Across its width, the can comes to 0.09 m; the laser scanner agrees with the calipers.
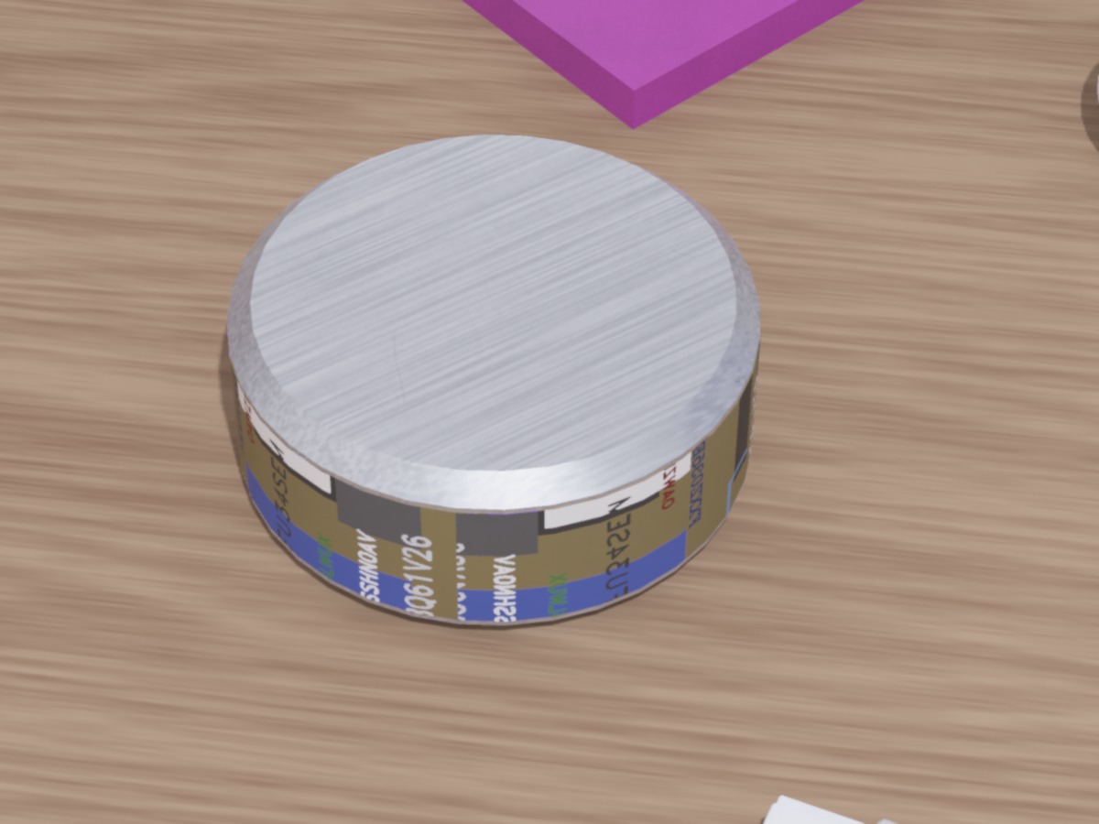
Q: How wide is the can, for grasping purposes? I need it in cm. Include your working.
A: Actual span = 9.0 cm, as given
No estimate is needed, so the answer is 9.0 cm.
